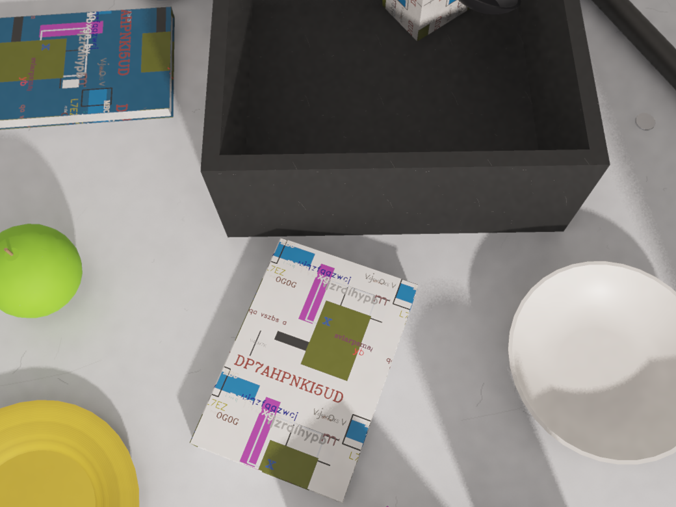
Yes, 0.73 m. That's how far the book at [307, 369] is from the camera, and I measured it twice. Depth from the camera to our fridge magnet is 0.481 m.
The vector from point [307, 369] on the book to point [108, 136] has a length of 0.404 m.
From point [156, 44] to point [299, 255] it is 0.361 m.
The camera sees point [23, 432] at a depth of 0.728 m.
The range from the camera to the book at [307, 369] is 0.73 m.
